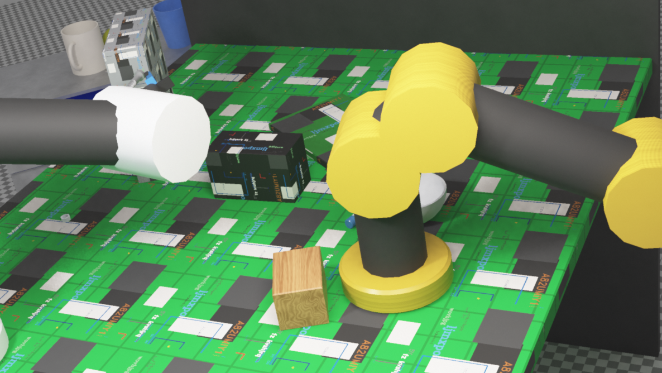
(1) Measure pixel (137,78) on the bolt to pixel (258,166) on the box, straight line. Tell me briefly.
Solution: They're about 0.21 m apart.
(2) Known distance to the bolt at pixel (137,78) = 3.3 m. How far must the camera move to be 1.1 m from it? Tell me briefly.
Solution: It works out to 2.2 m.
